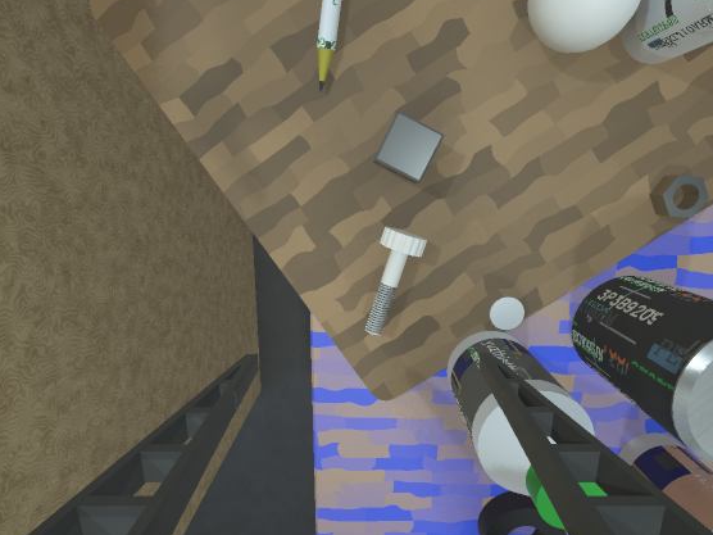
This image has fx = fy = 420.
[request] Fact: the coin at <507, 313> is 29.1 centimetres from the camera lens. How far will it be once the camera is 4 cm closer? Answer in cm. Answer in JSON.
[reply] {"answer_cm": 25.1}
